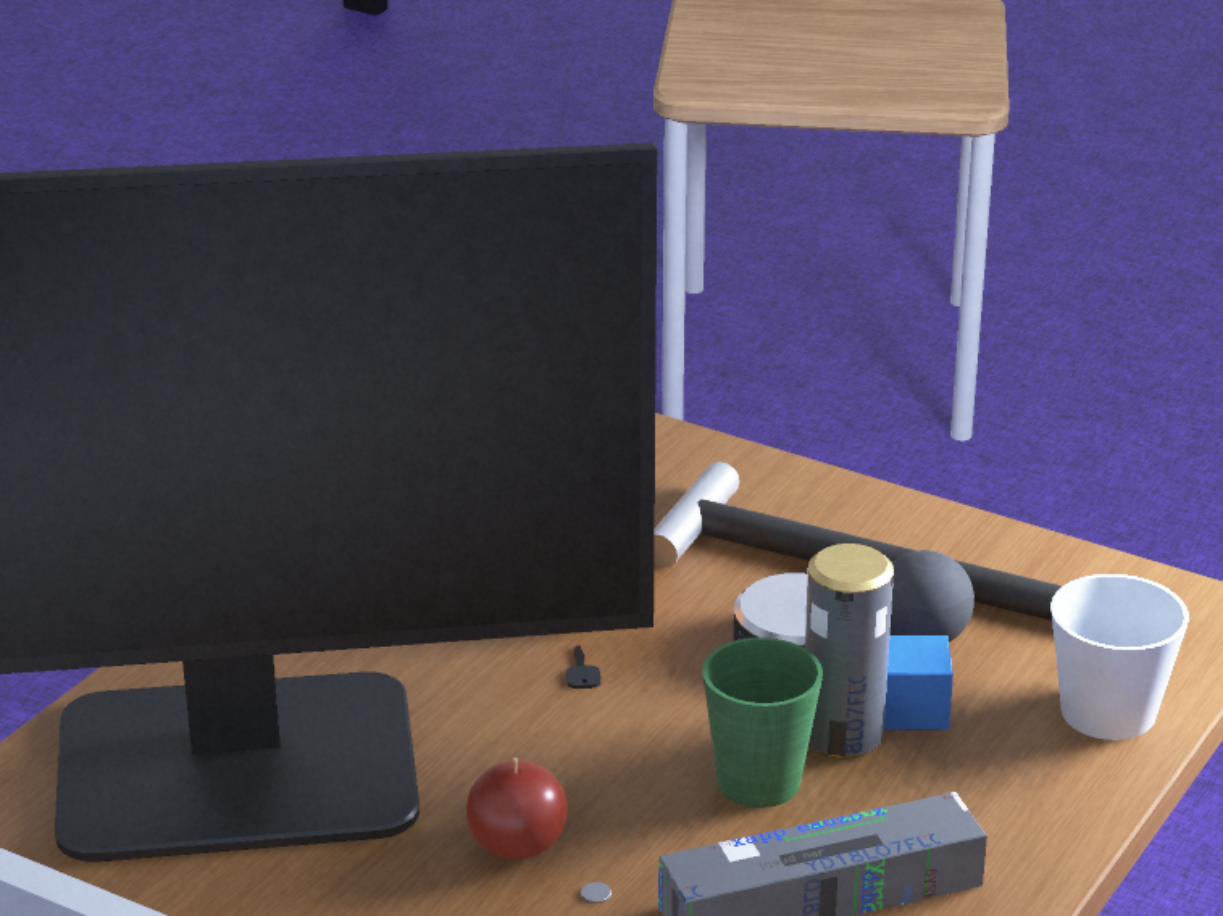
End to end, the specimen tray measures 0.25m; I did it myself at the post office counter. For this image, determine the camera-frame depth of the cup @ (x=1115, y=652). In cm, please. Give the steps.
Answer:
Actual size ≈ 10.9 cm
Opposite edges: (1120, 574), (1120, 739)
Size in pixels = 739 - 574 = 165 px
Focal length ≈ 2900 px
Distance = focal length · actual size / size in pixels = 2900 · 10.9 / 165 = 191.6 cm
